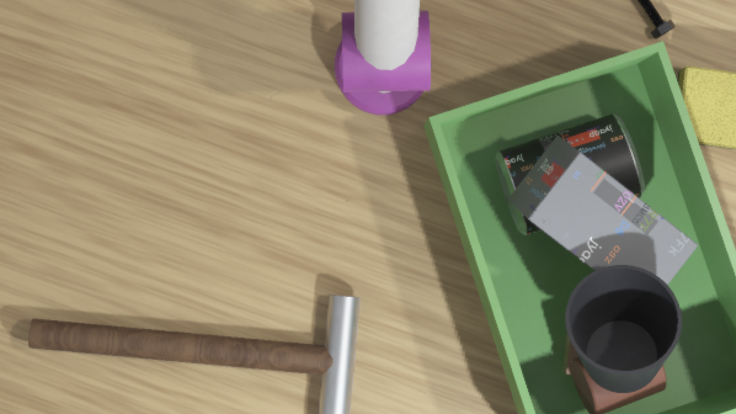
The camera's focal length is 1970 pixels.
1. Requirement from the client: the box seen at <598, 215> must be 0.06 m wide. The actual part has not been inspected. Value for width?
Approx. 0.07 m
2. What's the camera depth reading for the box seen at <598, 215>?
Approx. 1.56 m
